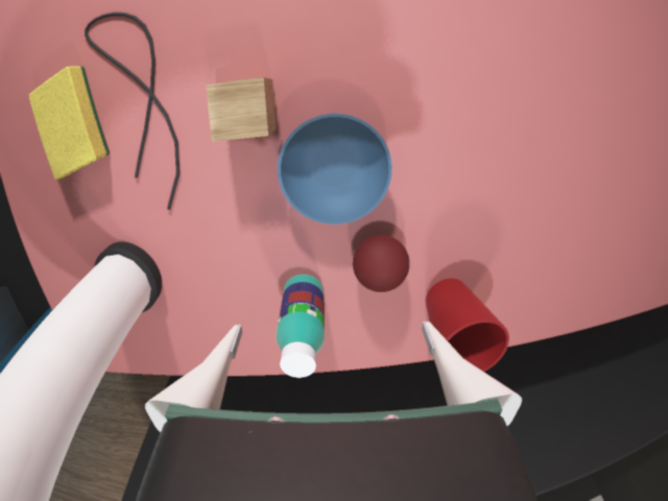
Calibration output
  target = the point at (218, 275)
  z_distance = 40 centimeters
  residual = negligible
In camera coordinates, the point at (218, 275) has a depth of 40 centimeters.
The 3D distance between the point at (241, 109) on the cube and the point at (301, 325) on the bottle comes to 20.5 centimeters.
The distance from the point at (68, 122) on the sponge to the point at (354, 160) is 31.9 centimeters.
